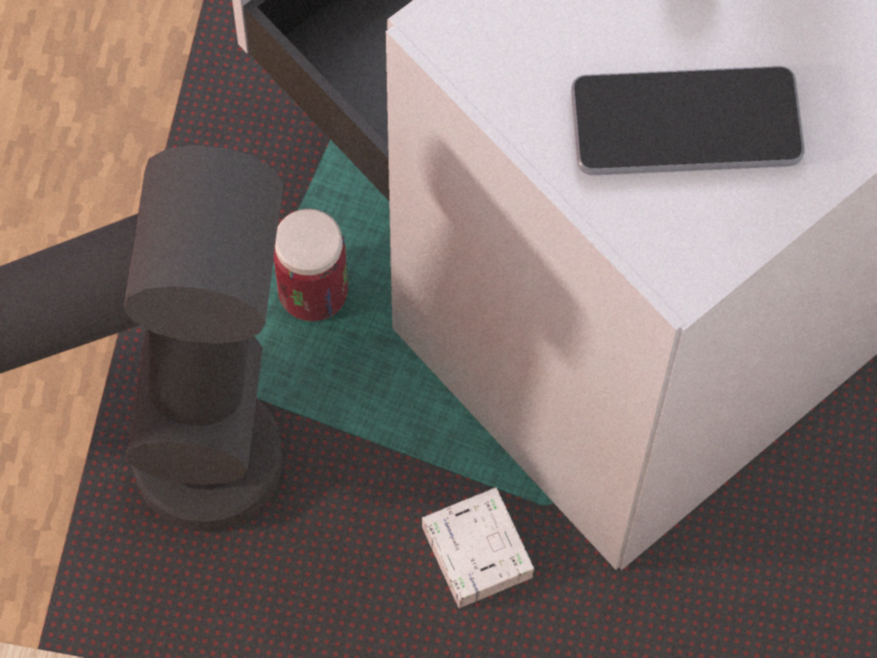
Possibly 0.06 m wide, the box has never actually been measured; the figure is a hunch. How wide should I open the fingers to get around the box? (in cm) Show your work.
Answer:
Depth ≈ 214.5 cm
Edge pixels: (440, 564), (515, 530)
Apparent span = sqrt((515 - 440)^2 + (564 - 530)^2) = 82 px
Focal length ≈ 2460 px
Actual span = depth * apparent span / focal length = 214.5 * 82 / 2460 = 7.2 cm
